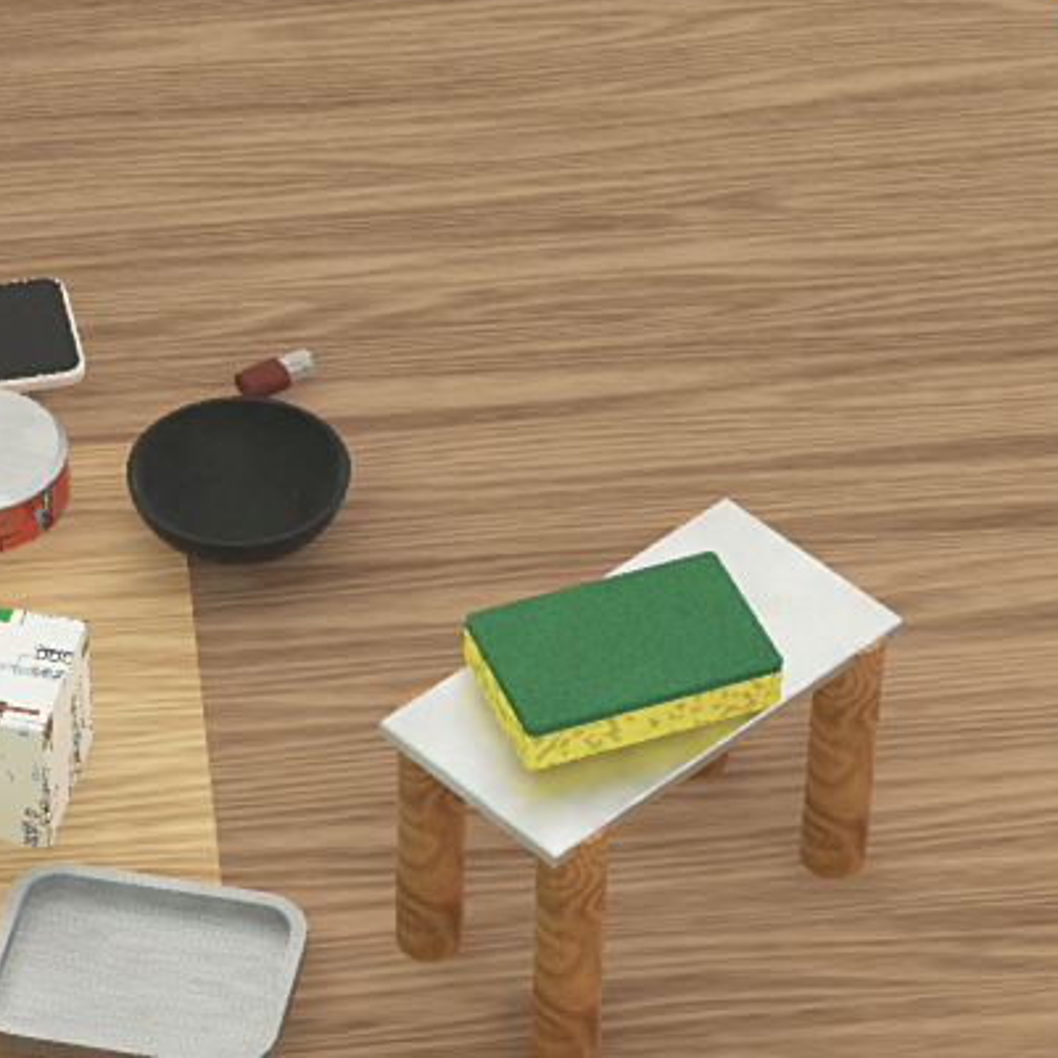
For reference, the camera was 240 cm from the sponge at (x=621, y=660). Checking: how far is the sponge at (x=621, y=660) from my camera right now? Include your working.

Depth ≈ 240.0 cm (from the question)
So the depth is 240.0 cm.
